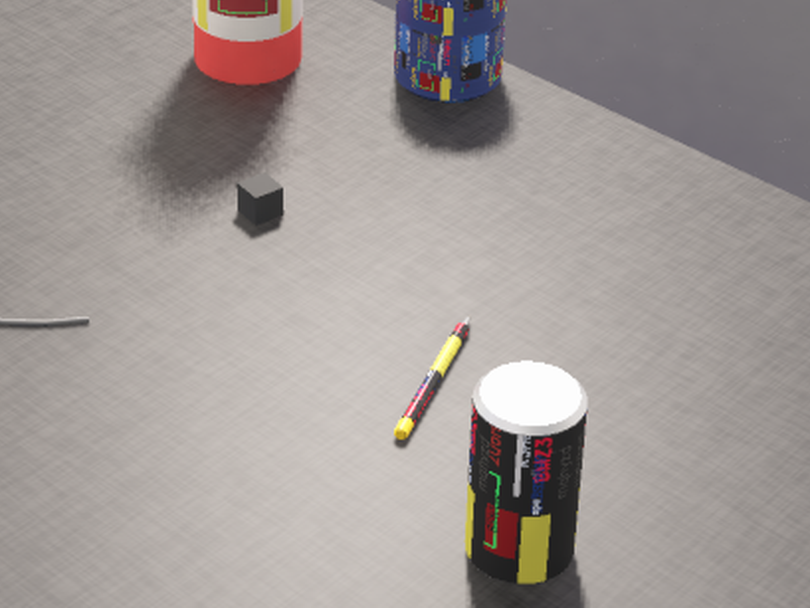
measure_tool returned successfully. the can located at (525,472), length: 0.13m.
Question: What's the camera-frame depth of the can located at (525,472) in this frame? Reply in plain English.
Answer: The distance from the camera to the can located at (525,472) is 1.25m.

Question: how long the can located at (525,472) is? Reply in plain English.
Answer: Along its longest axis, the can located at (525,472) measures 0.13m.

